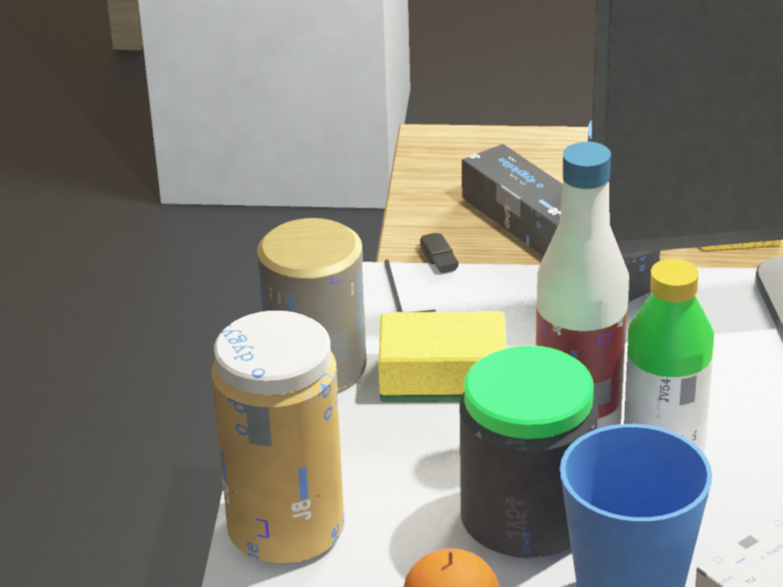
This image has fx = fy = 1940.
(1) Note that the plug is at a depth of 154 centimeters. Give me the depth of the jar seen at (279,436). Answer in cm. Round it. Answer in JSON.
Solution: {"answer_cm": 120}
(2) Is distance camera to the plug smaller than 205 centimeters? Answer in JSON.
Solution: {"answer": true}
